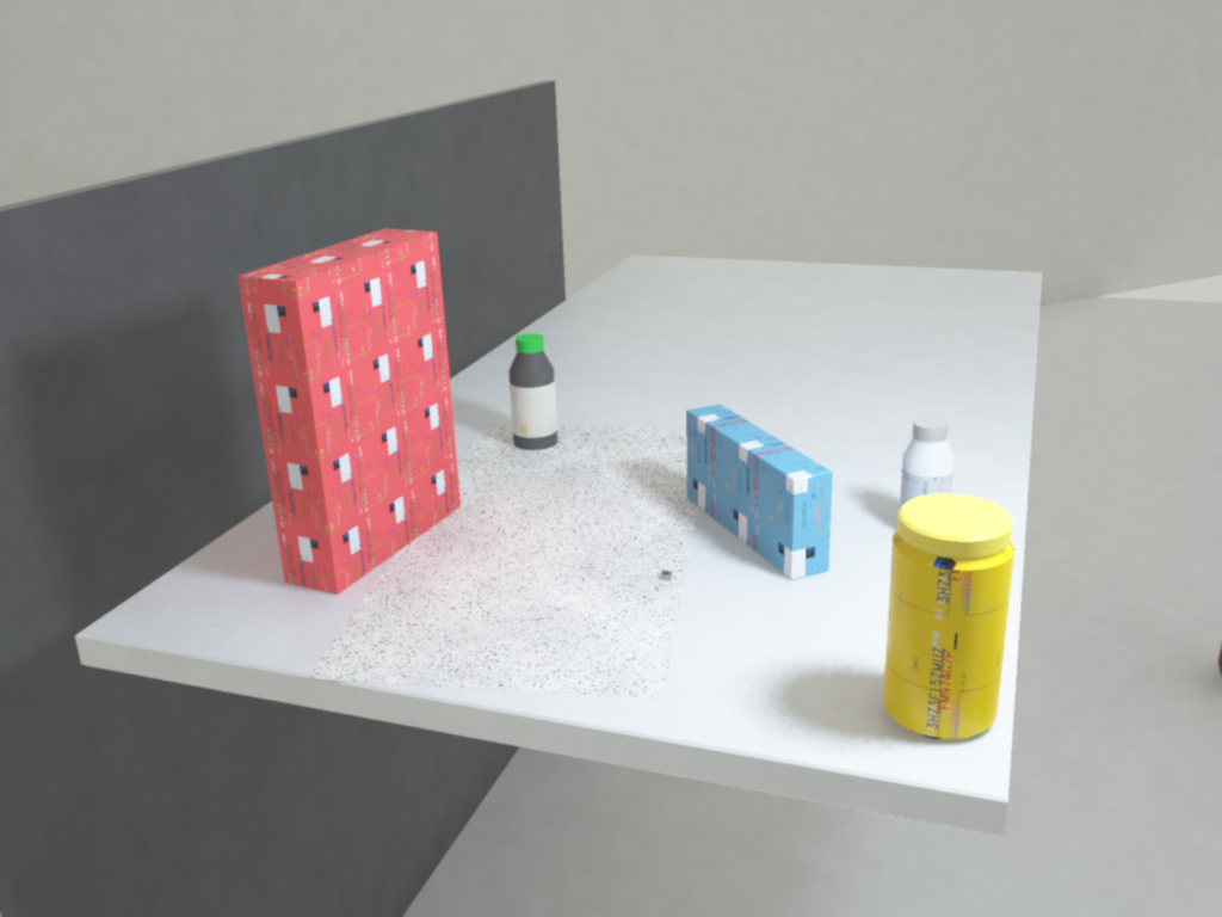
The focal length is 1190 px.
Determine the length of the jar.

16 cm

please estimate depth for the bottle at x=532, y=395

127.1 cm

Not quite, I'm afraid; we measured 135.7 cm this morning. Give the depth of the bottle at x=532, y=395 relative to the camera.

135.7 cm

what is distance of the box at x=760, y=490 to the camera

108.8 cm

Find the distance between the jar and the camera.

79.6 cm

